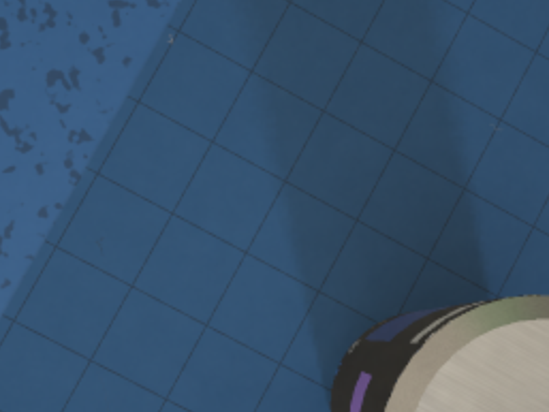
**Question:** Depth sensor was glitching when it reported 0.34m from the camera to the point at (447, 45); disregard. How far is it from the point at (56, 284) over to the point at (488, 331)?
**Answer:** about 0.165m

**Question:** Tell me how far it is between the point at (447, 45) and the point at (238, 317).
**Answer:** about 0.102m

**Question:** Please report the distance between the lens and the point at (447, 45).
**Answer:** about 0.295m

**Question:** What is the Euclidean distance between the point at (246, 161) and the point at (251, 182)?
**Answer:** about 0.006m

